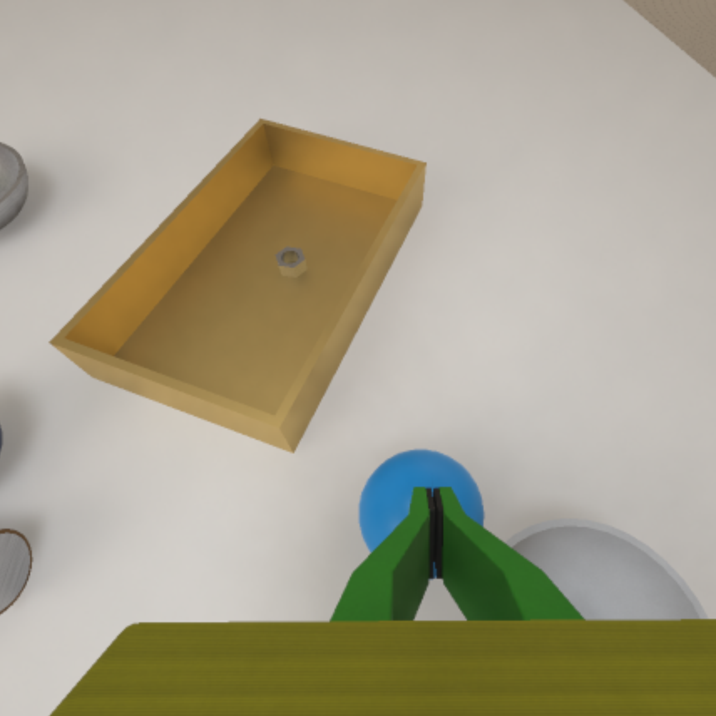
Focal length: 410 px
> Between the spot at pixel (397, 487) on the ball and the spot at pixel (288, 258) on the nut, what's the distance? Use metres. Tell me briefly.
They're about 0.174 meters apart.
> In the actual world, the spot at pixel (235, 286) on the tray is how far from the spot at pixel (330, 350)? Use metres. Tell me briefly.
Close to 0.088 meters.
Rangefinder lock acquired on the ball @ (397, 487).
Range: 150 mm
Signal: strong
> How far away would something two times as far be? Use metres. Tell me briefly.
Going by the figure you gave, it's 0.3 meters.
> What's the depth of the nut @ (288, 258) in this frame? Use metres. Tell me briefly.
That's 0.277 meters.
